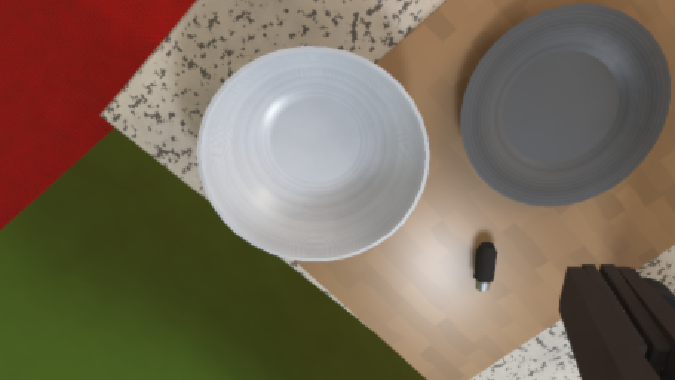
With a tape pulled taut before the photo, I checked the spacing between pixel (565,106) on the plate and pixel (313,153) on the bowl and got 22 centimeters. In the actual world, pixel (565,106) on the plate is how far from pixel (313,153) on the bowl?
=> 22 centimeters
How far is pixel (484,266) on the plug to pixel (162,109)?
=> About 32.2 centimeters
